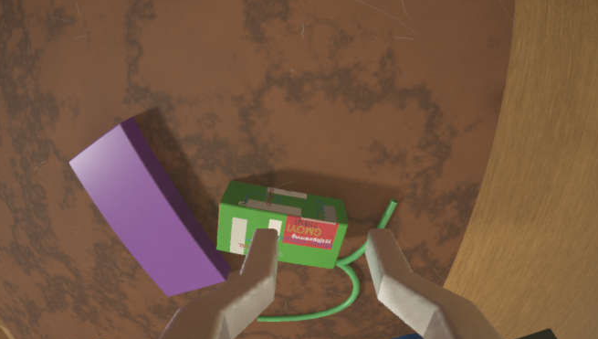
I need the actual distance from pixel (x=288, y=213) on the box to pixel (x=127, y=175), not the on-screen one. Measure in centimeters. 12.6
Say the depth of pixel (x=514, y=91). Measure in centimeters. 94.9
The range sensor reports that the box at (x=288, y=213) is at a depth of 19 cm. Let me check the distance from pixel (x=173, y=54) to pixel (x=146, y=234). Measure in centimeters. 13.5
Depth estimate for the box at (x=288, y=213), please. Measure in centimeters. 19
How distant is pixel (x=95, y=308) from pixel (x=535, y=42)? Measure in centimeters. 135.4
